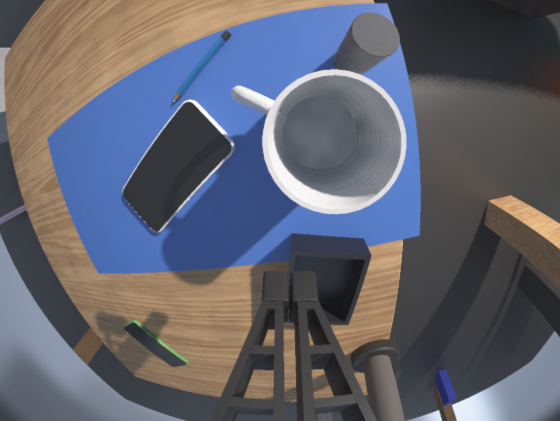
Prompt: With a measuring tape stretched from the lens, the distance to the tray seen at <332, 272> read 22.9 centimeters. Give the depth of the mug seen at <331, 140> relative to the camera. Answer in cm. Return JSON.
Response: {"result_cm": 17.9}

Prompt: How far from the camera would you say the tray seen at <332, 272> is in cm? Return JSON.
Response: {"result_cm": 22.9}

